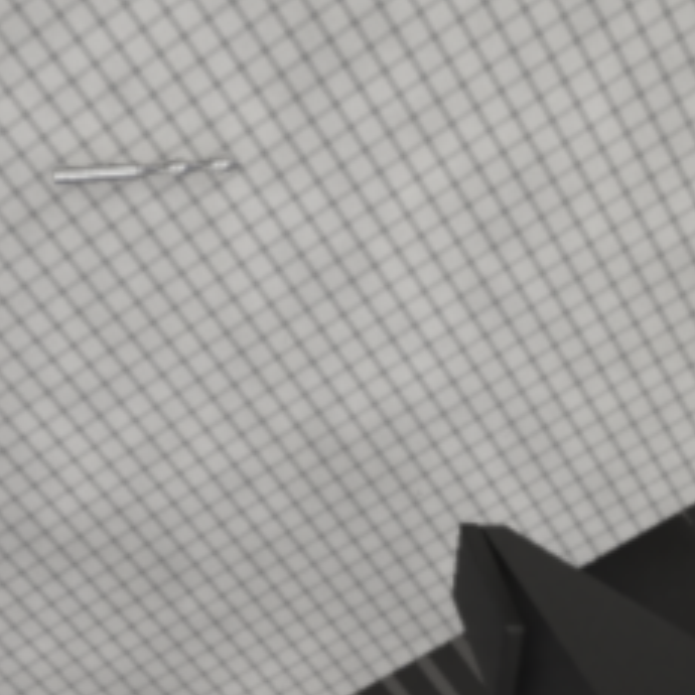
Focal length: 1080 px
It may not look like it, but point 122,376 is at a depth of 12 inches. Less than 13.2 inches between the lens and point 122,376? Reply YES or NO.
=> YES
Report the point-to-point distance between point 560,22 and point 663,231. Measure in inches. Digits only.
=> 2.7
